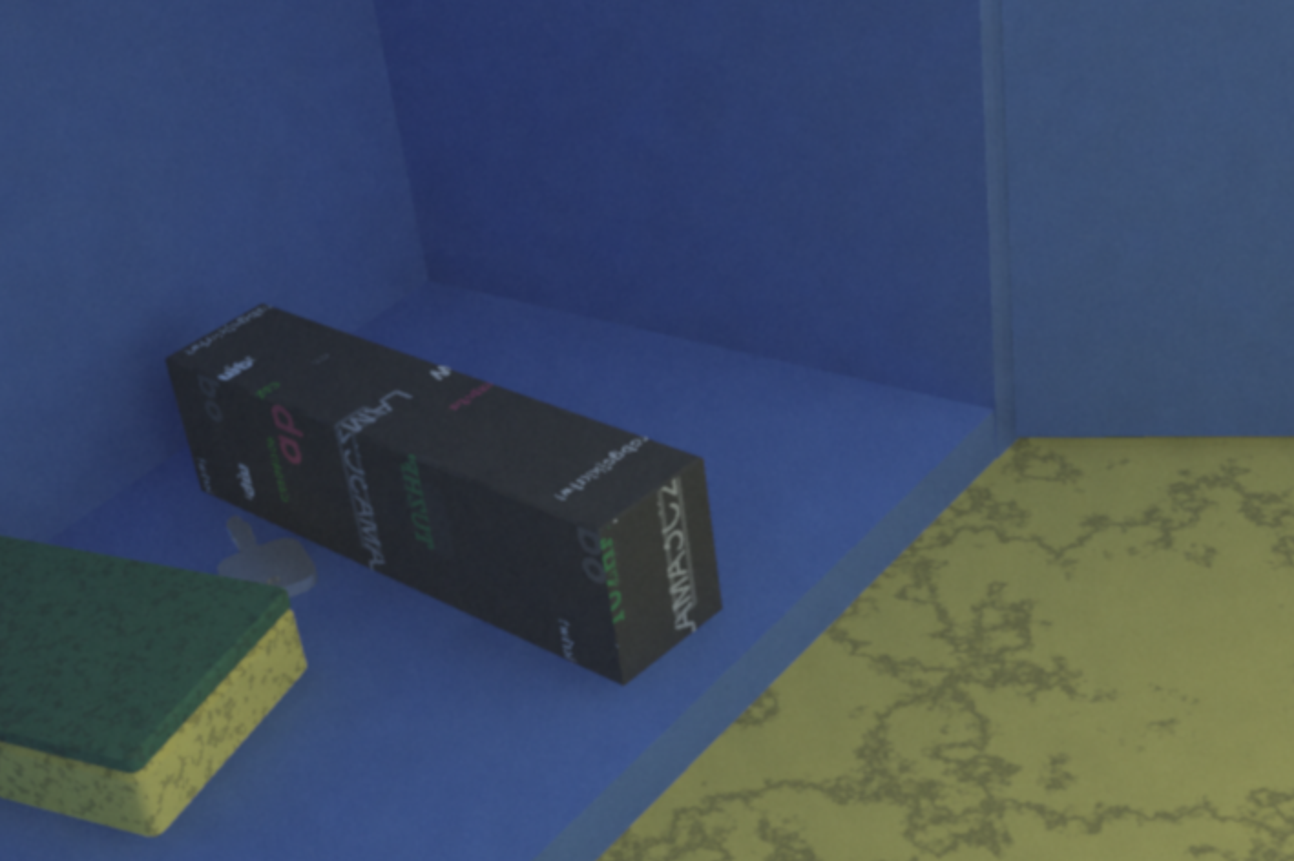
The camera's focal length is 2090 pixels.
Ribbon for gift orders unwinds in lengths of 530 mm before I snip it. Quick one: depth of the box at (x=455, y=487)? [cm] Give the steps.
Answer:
Physical size ≈ 6.0 cm
Edge pixels: (399, 580), (490, 383)
Size in the image = √((490 − 399)² + (580 − 383)²) = 217 px
Distance = focal length × physical size / size in the image = 2090 × 6.0 / 217 = 57.8 cm
